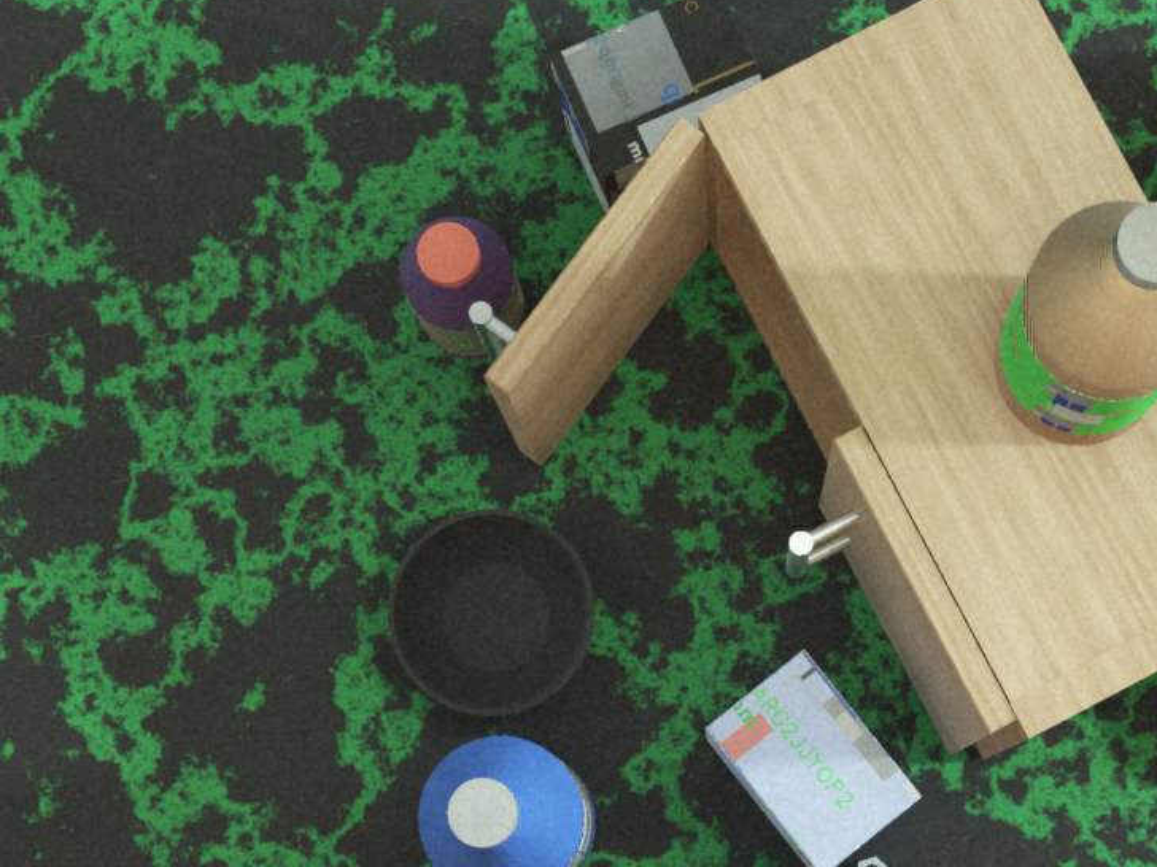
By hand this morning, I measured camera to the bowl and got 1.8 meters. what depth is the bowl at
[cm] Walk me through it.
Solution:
Depth ~ 180.0 cm (given)
Answer: 180.0 cm
